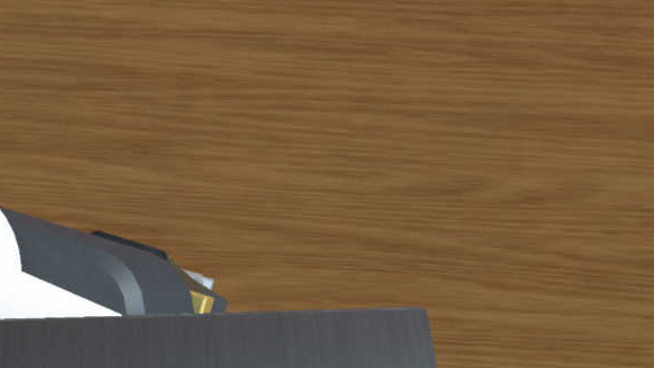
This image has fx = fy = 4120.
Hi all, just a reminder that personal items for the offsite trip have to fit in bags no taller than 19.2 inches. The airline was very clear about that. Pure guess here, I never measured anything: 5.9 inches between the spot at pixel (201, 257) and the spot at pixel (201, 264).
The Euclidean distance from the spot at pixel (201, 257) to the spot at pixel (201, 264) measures 0.2 inches.
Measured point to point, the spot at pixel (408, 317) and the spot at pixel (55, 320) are 2.1 inches apart.
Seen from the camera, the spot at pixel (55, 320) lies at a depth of 24.1 inches.
